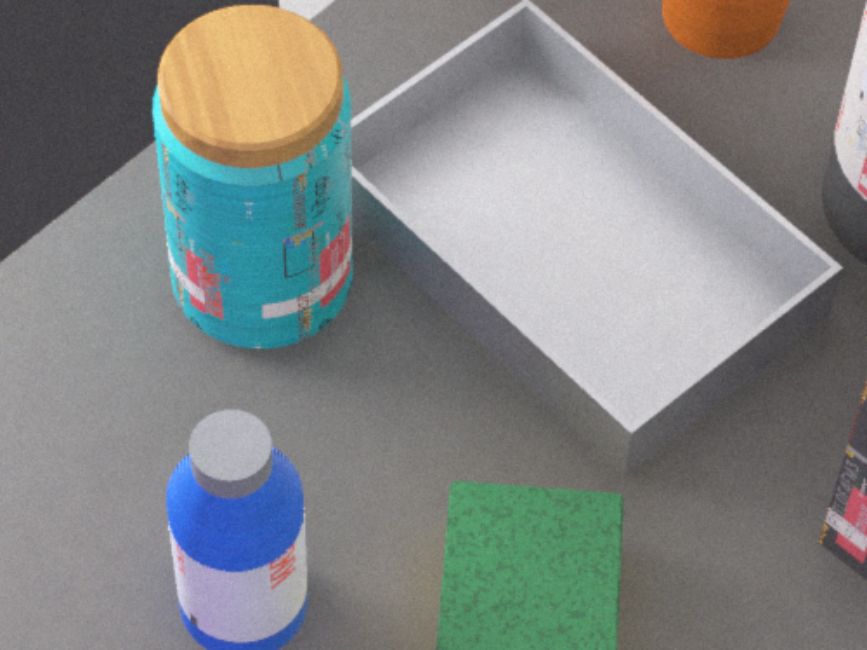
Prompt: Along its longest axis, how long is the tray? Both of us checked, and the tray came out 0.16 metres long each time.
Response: 0.16 metres.

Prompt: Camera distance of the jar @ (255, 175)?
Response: 0.834 metres.

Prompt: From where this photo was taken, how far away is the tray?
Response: 0.942 metres.

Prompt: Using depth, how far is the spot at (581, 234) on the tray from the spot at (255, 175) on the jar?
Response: 0.155 metres

